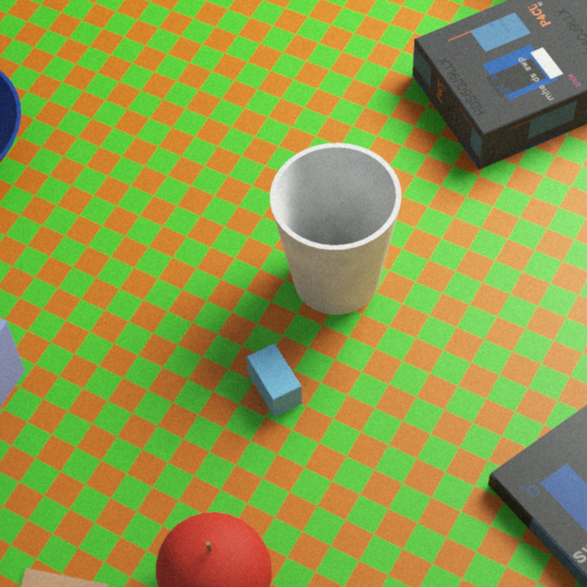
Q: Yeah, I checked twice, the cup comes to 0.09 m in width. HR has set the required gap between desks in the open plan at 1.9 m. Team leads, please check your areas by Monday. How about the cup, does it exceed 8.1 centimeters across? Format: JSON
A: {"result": true}
